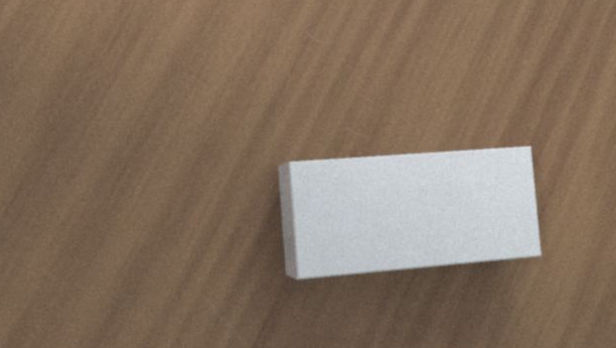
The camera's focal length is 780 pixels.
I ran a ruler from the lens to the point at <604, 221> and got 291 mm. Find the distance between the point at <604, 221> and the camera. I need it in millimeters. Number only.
291
